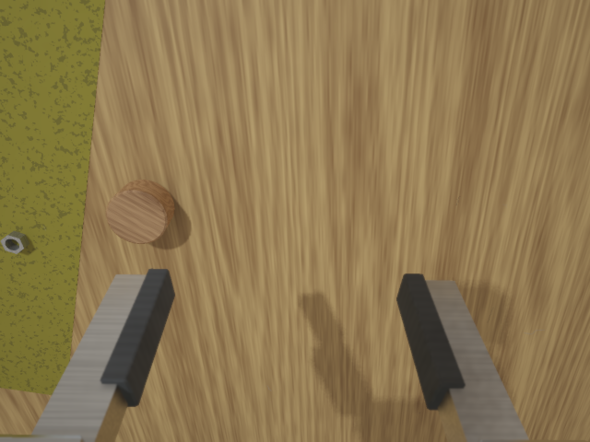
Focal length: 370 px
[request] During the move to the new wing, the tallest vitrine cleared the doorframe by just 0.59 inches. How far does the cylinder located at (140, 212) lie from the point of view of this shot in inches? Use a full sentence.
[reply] Along the camera's viewing axis, the cylinder located at (140, 212) is 9 inches out.
